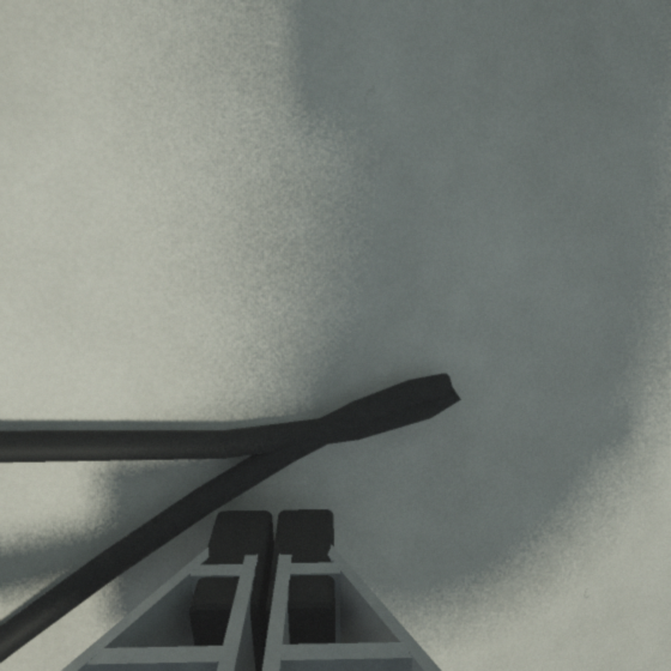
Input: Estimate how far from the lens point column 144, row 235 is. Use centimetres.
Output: ~7.9 centimetres.
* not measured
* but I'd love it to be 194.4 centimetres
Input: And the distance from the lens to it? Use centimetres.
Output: ~7.9 centimetres.
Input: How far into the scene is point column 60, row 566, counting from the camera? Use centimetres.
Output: ~8.5 centimetres.
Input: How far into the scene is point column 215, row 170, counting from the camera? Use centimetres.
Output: ~8.1 centimetres.
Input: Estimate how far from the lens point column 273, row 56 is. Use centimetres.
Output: ~8 centimetres.
